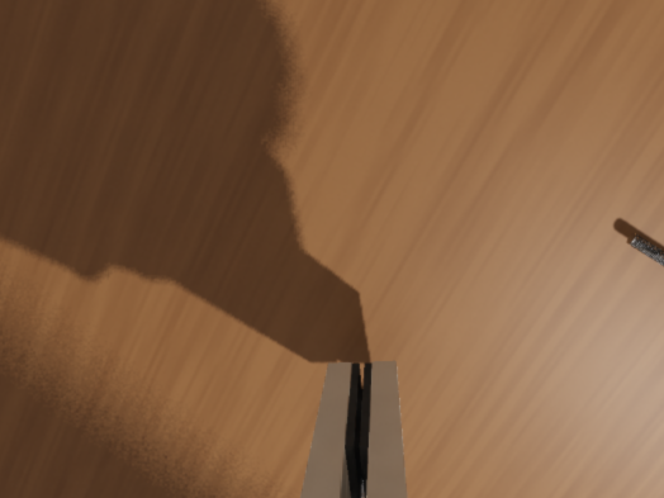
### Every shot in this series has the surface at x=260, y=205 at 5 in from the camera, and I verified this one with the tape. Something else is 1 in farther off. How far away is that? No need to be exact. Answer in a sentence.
That would be 6 in.

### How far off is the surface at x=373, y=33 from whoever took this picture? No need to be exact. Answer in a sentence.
The distance between the lens and the surface at x=373, y=33 is 4 in.

